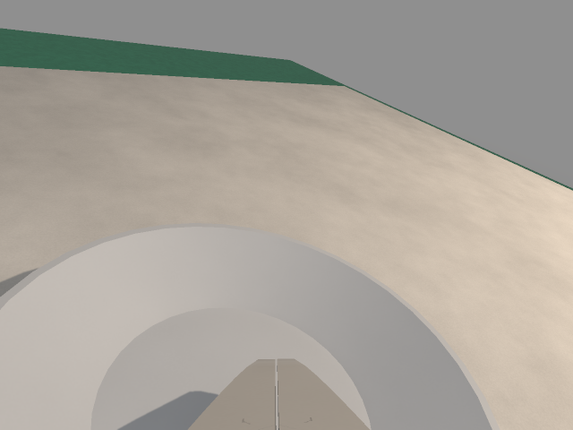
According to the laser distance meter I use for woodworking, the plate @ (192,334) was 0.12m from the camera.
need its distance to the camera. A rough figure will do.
0.12m
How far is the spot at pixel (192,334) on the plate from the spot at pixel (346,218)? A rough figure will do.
0.12m
